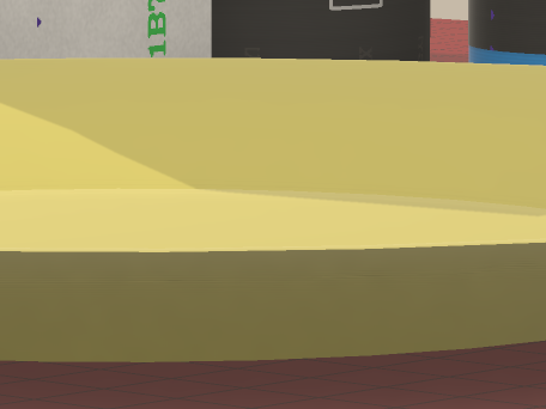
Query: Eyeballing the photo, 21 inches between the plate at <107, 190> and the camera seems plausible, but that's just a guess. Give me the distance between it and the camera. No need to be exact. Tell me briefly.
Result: The scene depth at the plate at <107, 190> is 27 inches.
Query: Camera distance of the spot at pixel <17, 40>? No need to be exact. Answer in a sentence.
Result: In camera coordinates, the spot at pixel <17, 40> has a depth of 31 inches.
